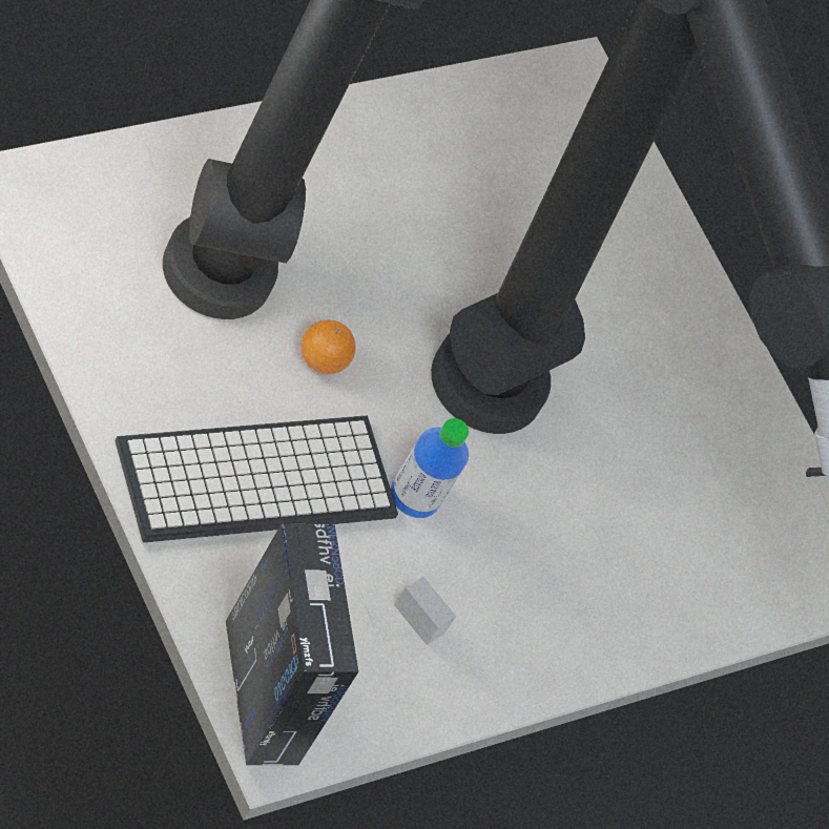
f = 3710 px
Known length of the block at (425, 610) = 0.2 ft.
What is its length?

0.2 ft.

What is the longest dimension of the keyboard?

0.9 ft.

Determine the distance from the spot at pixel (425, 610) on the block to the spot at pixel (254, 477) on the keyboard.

0.7 ft.

